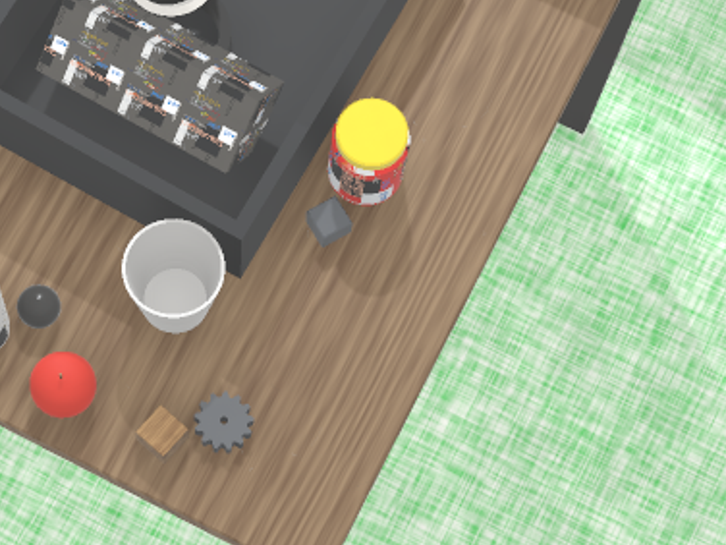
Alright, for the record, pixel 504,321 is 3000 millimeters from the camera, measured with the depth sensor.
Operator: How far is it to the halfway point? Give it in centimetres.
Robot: 150 centimetres
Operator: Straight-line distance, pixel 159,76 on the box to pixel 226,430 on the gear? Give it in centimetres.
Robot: about 32 centimetres
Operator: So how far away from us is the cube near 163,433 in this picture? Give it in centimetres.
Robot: about 217 centimetres
